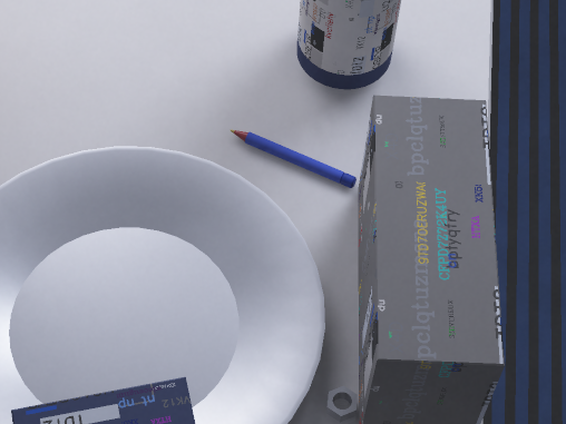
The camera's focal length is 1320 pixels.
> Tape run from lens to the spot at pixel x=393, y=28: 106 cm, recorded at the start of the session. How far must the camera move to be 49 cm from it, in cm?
57 cm
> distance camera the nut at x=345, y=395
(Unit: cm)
94 cm
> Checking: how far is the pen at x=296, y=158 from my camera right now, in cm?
104 cm
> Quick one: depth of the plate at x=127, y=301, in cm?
97 cm
